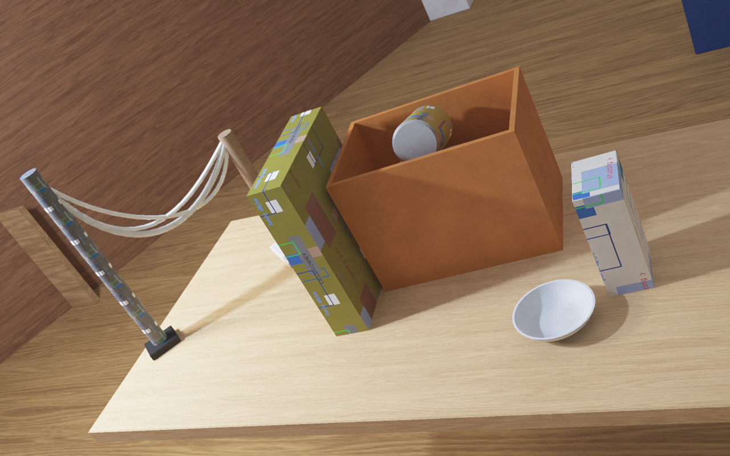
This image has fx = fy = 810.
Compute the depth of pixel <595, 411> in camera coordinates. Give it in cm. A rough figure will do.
96
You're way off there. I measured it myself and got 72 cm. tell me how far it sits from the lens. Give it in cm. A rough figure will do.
72
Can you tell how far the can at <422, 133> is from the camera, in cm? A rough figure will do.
91
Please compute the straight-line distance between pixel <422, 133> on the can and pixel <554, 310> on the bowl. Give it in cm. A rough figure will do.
24
